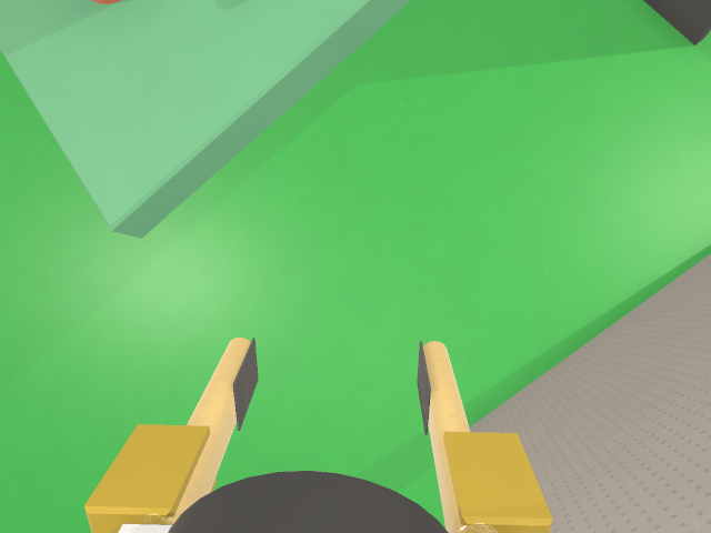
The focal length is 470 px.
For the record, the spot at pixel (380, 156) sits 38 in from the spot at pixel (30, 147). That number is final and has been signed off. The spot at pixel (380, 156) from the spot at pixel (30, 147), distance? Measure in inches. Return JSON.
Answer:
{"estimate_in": 38}
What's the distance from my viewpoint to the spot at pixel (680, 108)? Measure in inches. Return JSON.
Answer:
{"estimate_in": 34.9}
